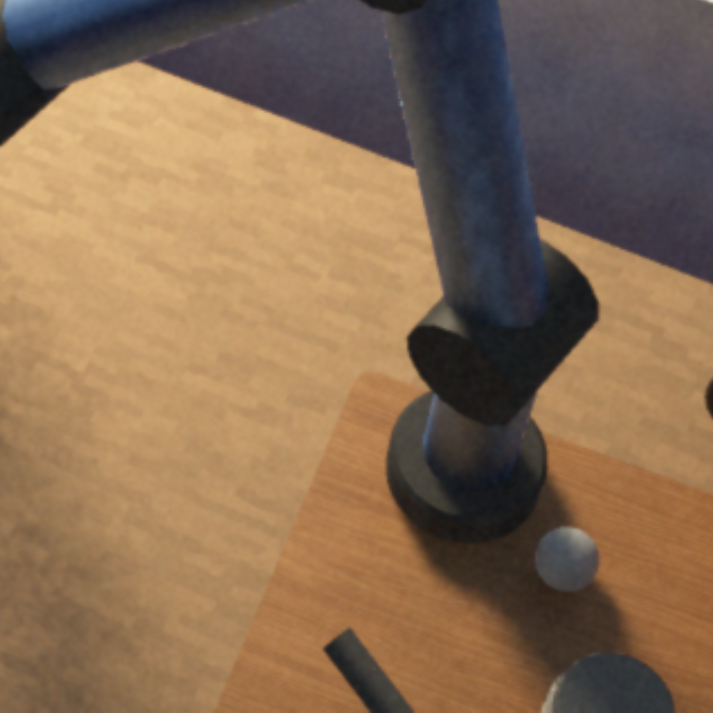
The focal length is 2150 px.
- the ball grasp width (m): 0.04
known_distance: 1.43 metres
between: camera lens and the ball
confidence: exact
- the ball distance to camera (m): 1.43
